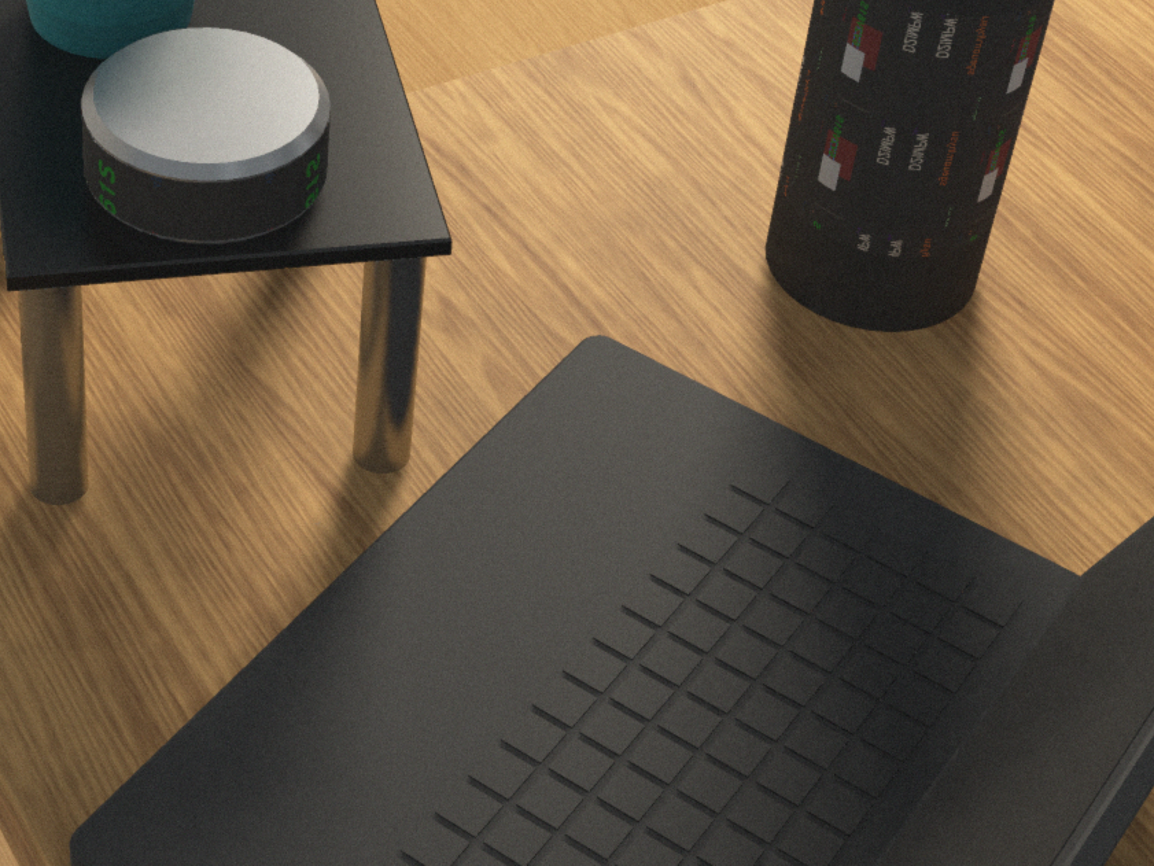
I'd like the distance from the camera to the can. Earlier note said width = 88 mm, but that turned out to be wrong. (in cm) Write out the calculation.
Physical size ≈ 8.3 cm
Opposite edges: (83, 135), (328, 135)
Apparent size = 328 - 83 = 245 px
Focal length ≈ 2530 px
Depth = focal length × physical size / apparent size = 2530 × 8.3 / 245 = 85.7 cm
